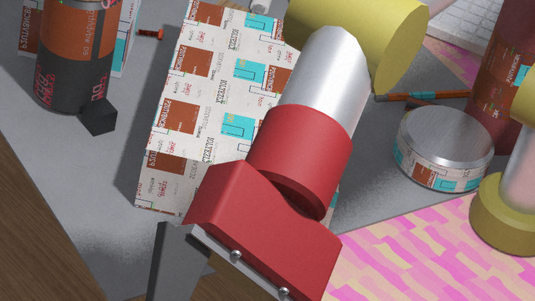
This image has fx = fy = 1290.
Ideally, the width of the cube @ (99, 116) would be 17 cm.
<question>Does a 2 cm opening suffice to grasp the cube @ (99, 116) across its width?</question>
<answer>no</answer>
